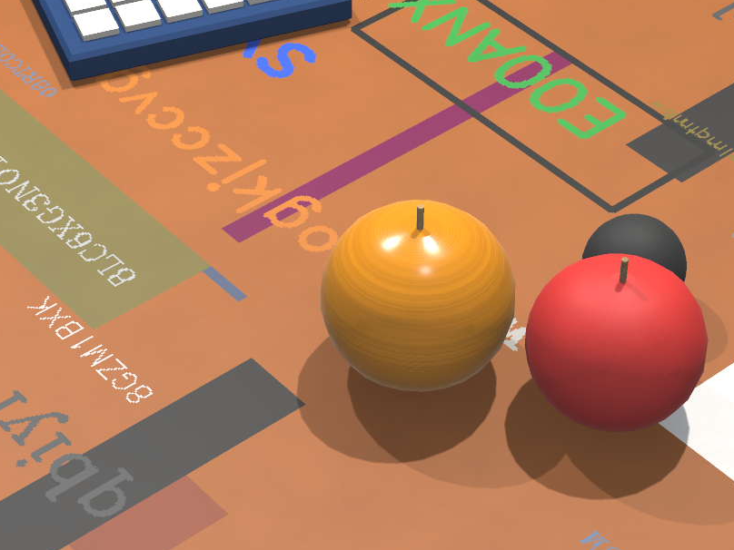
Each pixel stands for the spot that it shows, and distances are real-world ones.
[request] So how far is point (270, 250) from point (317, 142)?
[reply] The 3D distance between point (270, 250) and point (317, 142) comes to 71 mm.
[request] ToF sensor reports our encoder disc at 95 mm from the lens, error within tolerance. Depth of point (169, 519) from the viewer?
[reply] Relative to the camera, point (169, 519) sits at a depth of 830 mm.
